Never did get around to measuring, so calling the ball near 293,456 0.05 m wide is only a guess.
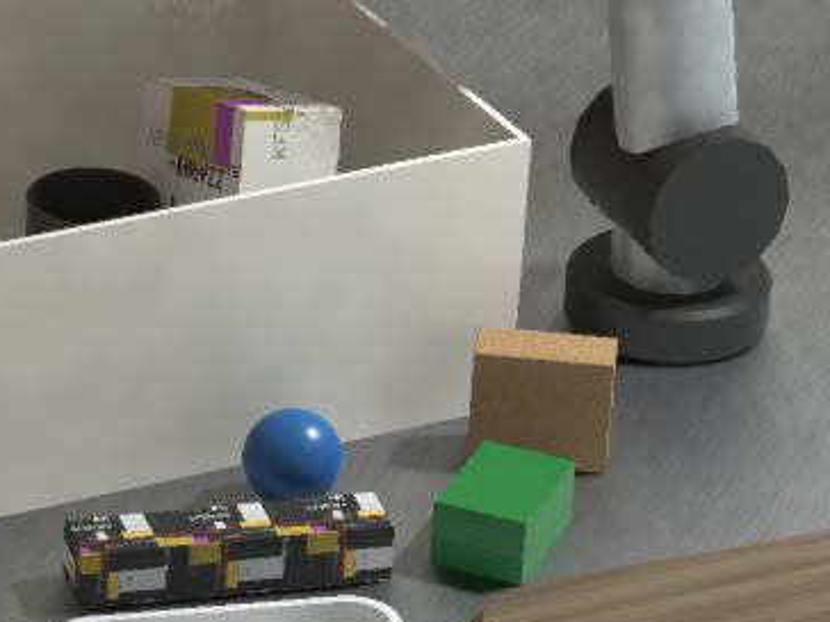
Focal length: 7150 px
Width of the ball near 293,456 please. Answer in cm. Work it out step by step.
Distance from the camera ~ 396.9 cm
Edge pixels: (242, 454), (343, 454)
Apparent size = 343 - 242 = 101 px
True size = distance from the camera * apparent size / focal length = 396.9 * 101 / 7150 = 5.6 cm
